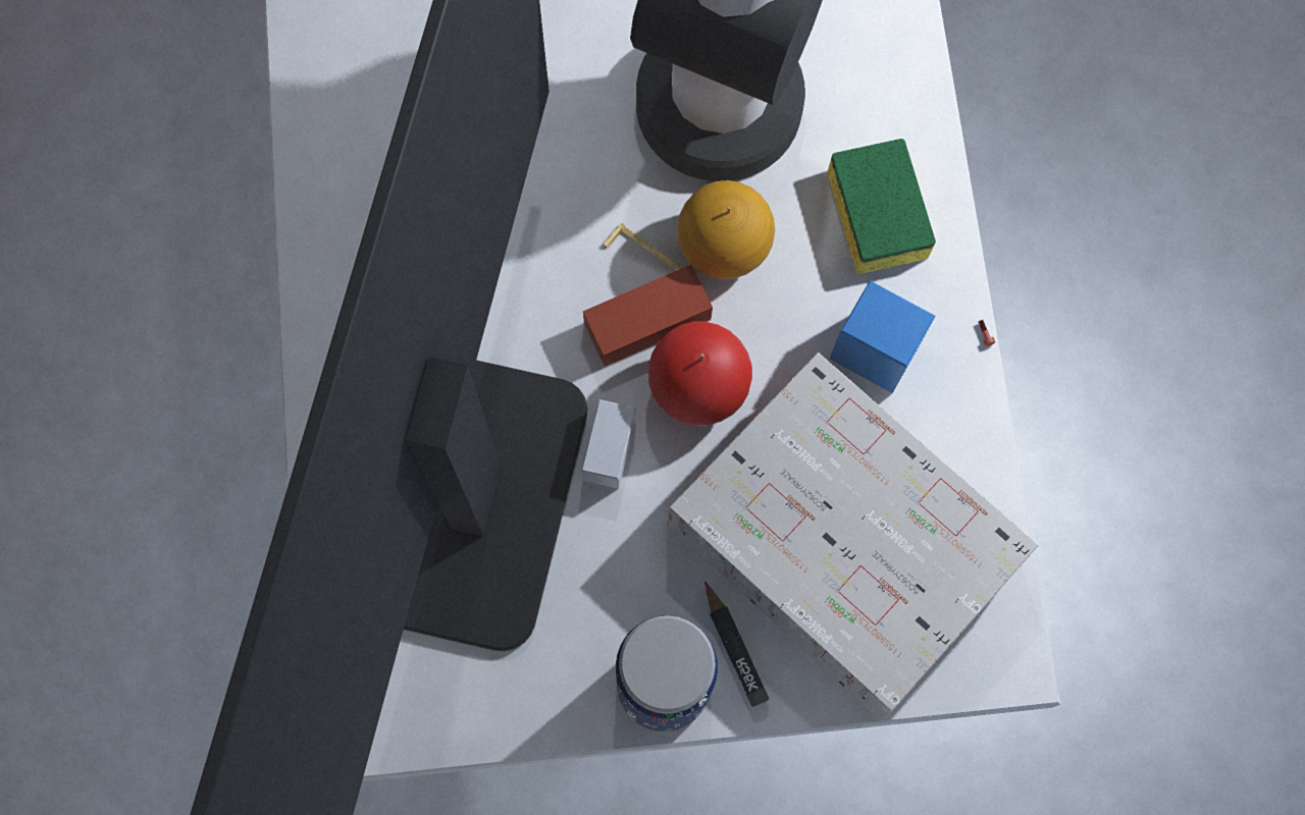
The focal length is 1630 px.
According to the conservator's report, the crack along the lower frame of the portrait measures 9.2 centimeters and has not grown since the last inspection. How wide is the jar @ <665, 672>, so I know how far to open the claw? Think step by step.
Depth ≈ 110.4 cm
Edges: (616, 673), (717, 673)
Apparent span = 717 − 616 = 101 px
True span = depth × apparent span ÷ focal length = 110.4 × 101 ÷ 1630 = 6.8 cm
